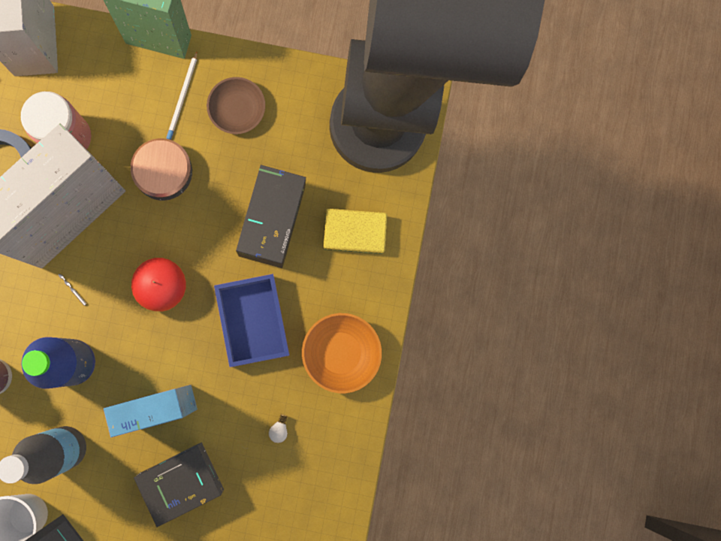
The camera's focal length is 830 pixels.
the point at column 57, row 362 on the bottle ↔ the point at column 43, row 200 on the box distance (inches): 8
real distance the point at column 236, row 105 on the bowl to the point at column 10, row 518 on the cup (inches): 26.2
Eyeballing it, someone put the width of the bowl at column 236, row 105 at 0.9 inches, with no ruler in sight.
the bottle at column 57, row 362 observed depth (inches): 40.9
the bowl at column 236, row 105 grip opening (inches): 3.3
